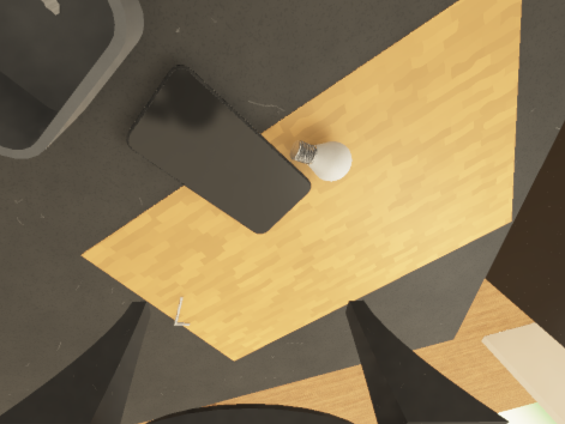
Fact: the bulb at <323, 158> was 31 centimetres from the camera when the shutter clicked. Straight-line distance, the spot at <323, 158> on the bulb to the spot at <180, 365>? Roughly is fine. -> about 45 centimetres
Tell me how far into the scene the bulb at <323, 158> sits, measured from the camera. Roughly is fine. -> 31 centimetres
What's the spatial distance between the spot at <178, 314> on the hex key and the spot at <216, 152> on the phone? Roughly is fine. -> about 26 centimetres
